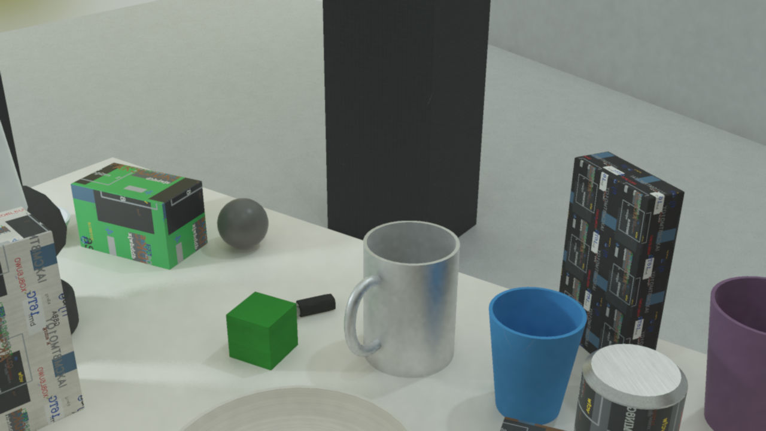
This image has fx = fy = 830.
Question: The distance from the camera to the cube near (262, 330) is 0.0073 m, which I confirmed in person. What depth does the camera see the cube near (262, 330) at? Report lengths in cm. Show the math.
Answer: 0.0073 m can't be right, so I'll go by the picture.
True size ≈ 6.8 cm
Opposite edges: (226, 320), (297, 340)
Size in the image = √((297 - 226)² + (340 - 320)²) = 74 px
Distance from the camera = focal length × true size / size in the image = 830 × 6.8 / 74 = 76.3 cm
